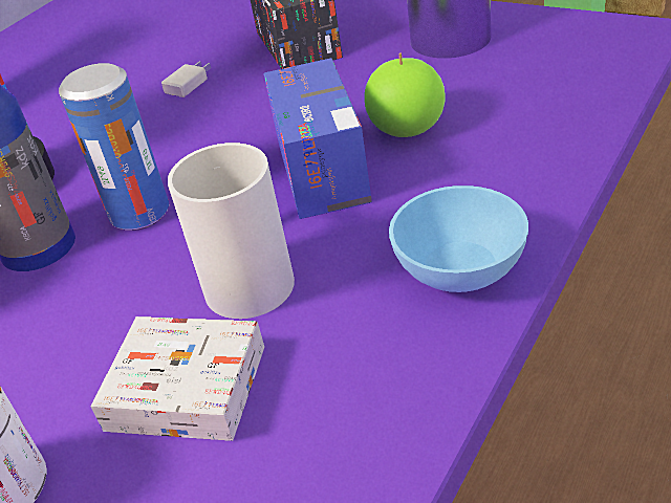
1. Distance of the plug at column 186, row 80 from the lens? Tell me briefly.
About 88.4 cm.
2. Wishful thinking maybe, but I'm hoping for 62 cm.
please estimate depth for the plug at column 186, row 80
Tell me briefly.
Looks like 88.4 cm.
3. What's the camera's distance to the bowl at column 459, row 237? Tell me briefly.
64.3 cm or so.
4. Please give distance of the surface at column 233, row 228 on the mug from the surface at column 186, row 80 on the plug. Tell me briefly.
Roughly 37 cm in a straight line.
